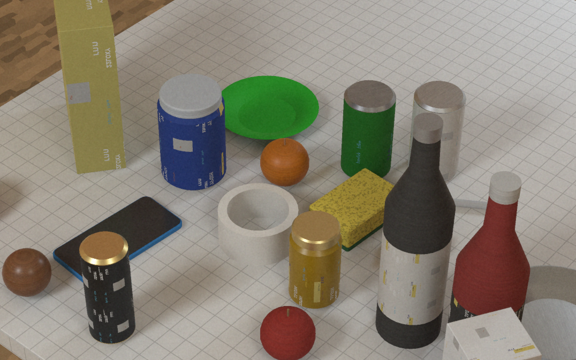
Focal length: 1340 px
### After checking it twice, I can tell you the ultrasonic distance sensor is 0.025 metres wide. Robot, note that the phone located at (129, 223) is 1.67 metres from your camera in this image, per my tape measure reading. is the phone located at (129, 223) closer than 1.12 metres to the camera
no

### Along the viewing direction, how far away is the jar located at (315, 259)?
1.51 metres

